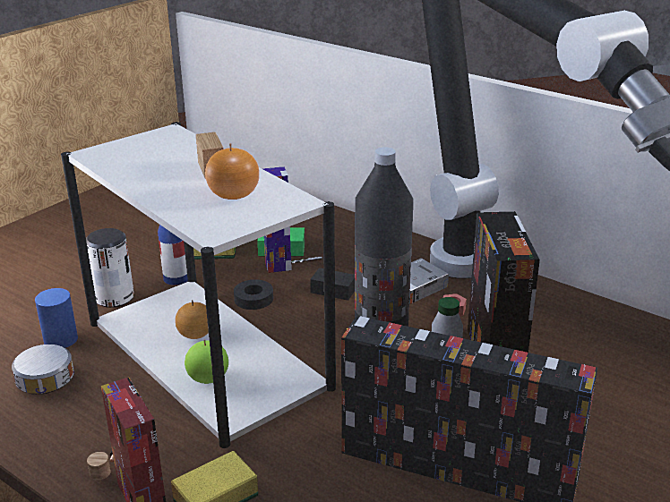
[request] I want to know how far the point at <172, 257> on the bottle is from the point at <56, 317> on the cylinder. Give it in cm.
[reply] 24 cm
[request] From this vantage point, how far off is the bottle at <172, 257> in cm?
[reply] 152 cm
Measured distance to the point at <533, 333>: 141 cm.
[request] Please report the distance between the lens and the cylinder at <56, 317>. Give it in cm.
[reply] 135 cm
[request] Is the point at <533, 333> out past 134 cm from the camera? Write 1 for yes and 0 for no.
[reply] 1
